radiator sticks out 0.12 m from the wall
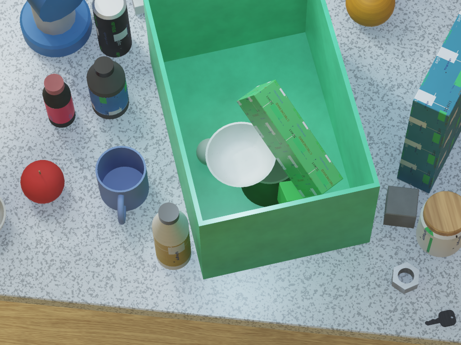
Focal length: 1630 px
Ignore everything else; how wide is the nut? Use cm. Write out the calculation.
Distance from the camera ≈ 243.5 cm
Edge pixels: (392, 276), (418, 278)
Size in the image = √((418 − 392)² + (278 − 276)²) = 26 px
True size = distance from the camera × size in the image ÷ focal length = 243.5 × 26 ÷ 1630 = 3.9 cm
